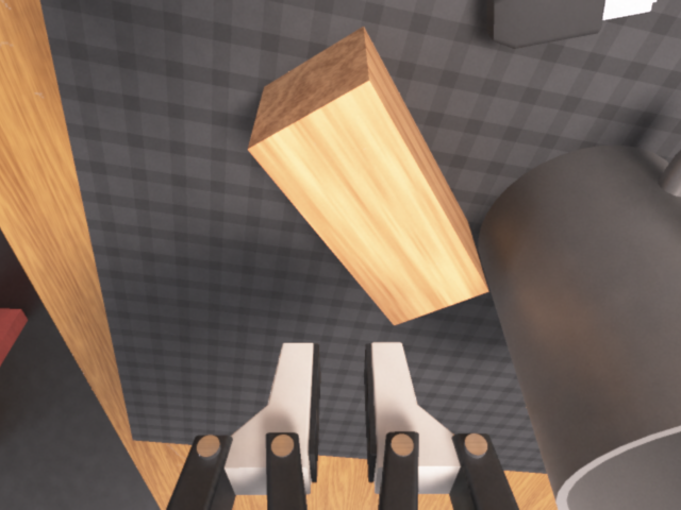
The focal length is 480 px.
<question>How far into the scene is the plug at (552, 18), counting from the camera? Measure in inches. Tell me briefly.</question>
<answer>Estimated at 5.5 inches.</answer>
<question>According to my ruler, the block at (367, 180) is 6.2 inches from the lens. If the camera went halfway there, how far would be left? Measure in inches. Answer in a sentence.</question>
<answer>It works out to 3.1 inches.</answer>
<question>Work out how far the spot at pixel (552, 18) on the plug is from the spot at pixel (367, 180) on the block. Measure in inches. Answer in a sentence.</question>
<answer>It comes to 3 inches.</answer>
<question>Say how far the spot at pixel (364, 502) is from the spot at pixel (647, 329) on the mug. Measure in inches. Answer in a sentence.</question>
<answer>I get 16.3 inches.</answer>
